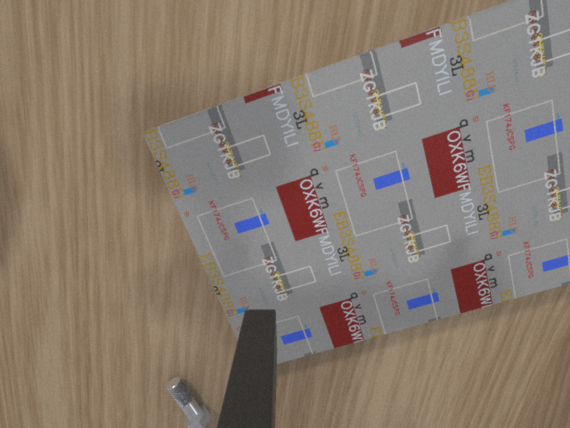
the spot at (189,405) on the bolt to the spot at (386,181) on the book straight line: 15 cm.
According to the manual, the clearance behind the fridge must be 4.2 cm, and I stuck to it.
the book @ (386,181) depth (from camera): 16.5 cm.
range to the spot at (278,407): 22 cm.
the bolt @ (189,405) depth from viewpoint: 20.8 cm.
